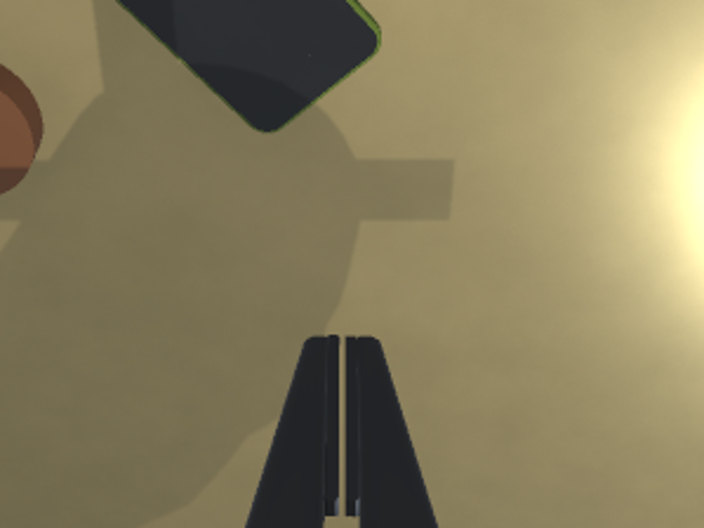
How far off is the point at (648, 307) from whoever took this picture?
about 54.2 cm
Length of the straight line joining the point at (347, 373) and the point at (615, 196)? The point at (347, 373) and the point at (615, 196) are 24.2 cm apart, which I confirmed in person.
24.2 cm
